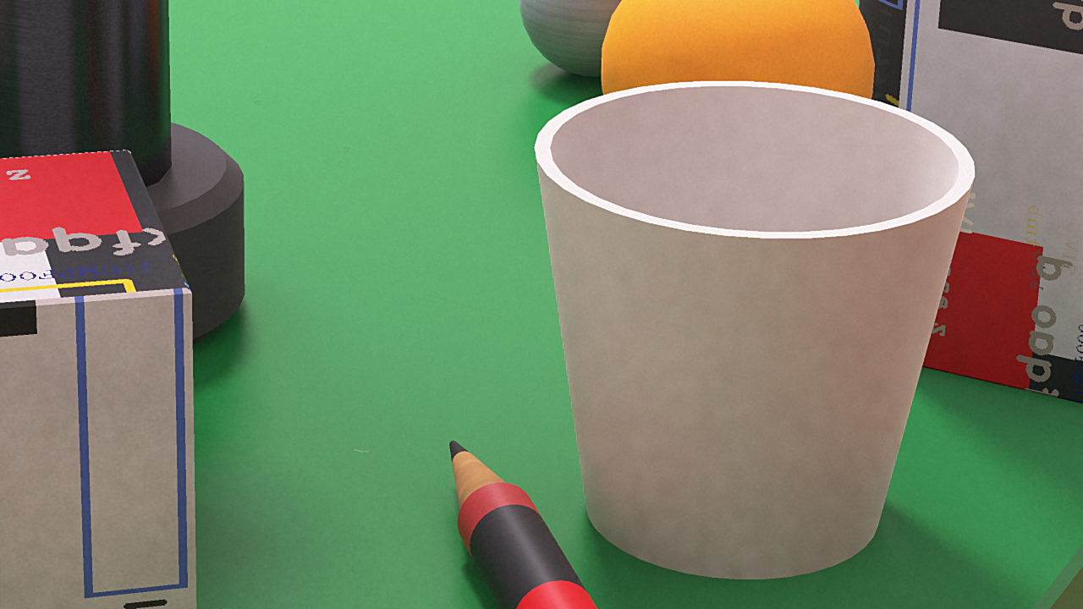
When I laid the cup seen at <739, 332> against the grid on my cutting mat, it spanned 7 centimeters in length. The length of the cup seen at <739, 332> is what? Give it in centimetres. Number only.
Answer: 7
